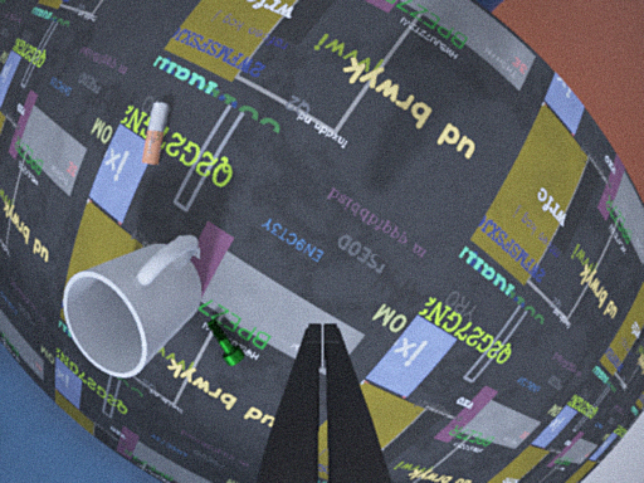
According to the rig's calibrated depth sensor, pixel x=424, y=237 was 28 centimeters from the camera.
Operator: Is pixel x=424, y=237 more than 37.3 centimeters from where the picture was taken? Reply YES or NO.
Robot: NO
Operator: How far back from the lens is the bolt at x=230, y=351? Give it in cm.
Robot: Depth: 28.5 centimeters.
